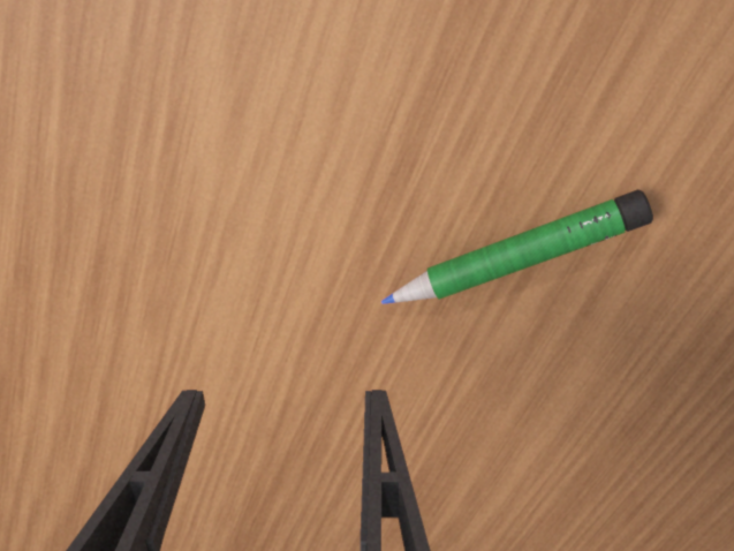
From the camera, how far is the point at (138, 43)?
20.2 centimeters
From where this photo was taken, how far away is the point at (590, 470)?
28.9 centimeters
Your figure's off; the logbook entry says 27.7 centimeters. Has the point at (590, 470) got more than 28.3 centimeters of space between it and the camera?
No
